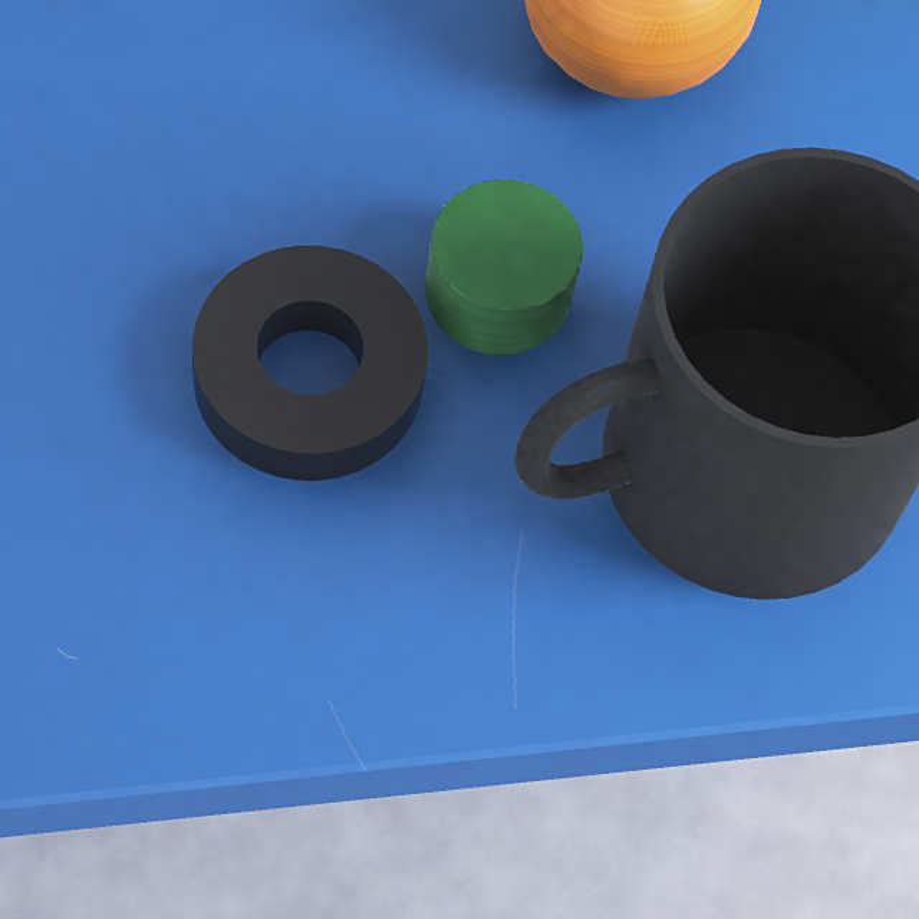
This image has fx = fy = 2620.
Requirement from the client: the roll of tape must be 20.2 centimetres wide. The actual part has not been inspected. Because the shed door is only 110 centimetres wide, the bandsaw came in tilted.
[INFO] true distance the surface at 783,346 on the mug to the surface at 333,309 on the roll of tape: 13.8 centimetres.
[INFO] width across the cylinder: 4.5 centimetres.
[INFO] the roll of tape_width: 6.9 centimetres.
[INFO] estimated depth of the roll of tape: 79.1 centimetres.
